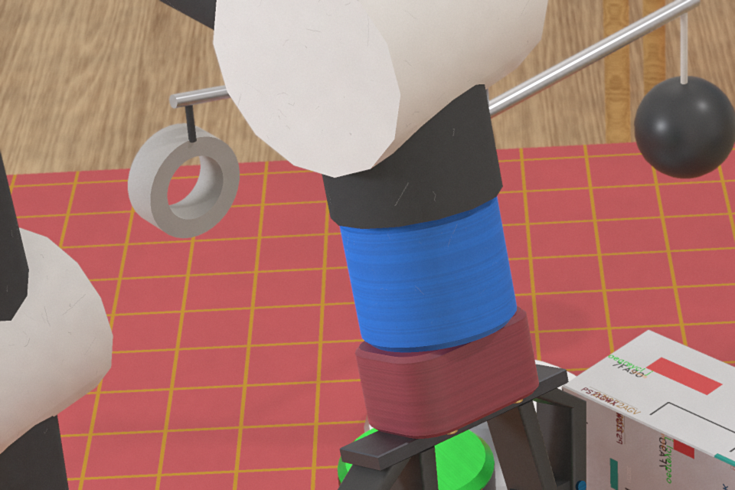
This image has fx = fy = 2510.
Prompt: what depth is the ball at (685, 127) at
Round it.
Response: 136 cm

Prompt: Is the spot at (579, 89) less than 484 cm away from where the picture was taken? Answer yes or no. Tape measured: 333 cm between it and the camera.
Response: yes

